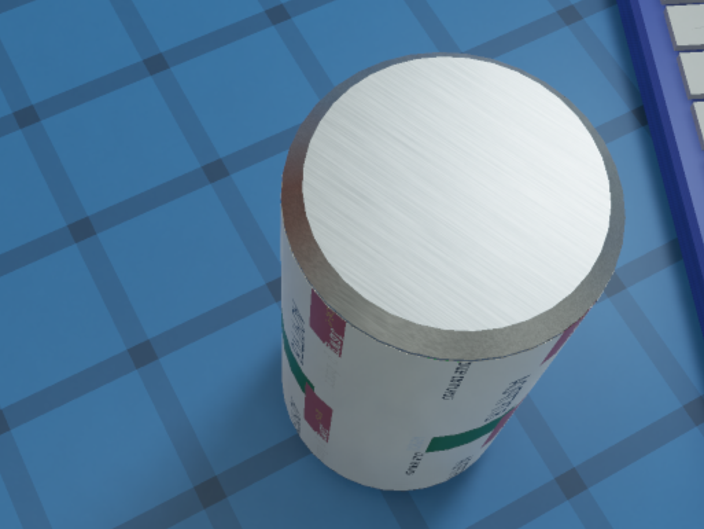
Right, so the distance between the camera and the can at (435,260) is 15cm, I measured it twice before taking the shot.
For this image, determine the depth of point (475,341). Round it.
Approximately 15cm.
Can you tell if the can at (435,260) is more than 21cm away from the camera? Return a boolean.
False
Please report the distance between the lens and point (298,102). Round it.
Approximately 28cm.
